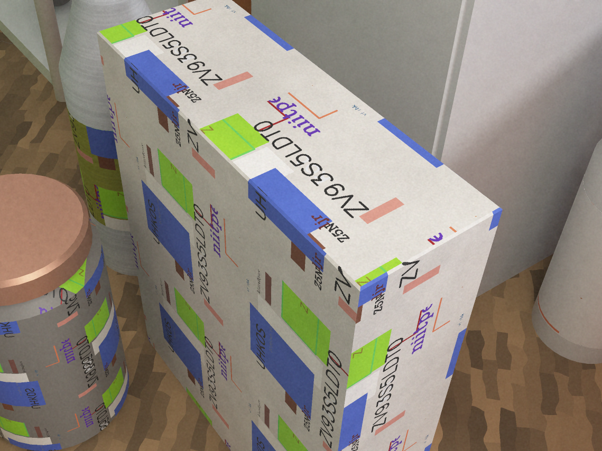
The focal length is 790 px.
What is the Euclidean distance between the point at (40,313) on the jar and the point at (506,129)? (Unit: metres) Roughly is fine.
0.23 metres

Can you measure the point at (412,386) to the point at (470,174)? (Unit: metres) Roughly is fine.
0.14 metres

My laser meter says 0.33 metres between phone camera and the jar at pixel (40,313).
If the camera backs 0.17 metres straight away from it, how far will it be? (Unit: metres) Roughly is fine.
0.5 metres

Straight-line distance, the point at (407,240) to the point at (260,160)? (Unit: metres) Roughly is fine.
0.06 metres

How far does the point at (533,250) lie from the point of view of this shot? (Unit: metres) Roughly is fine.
0.5 metres

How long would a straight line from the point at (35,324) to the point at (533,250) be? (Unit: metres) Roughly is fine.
0.31 metres

